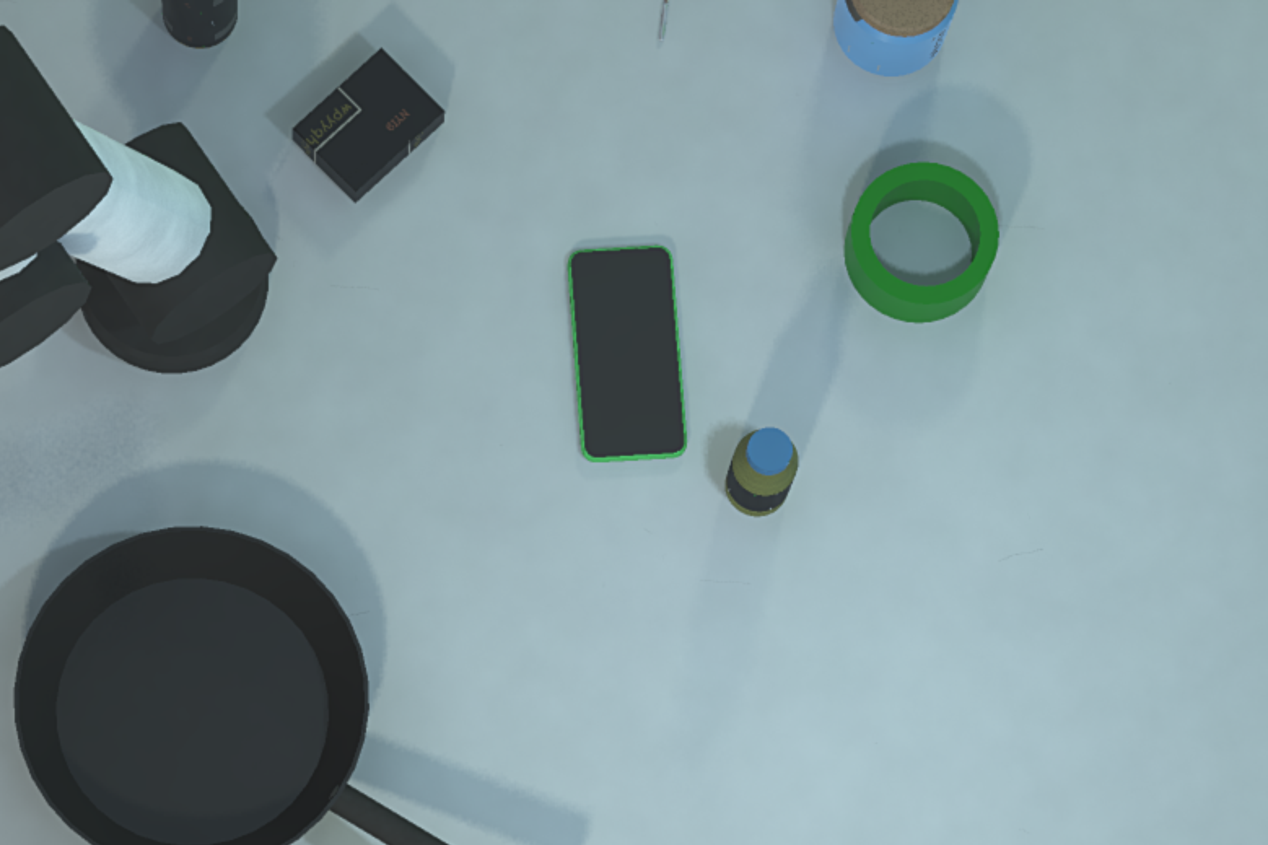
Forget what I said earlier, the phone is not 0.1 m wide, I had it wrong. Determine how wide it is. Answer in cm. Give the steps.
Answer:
Depth ≈ 369.3 cm
Endpoints: (575, 357), (679, 350)
Span in the image = √((679 − 575)² + (357 − 350)²) = 104 px
Focal length ≈ 5340 px
Actual span = depth × span in the image / focal length = 369.3 × 104 / 5340 = 7.2 cm
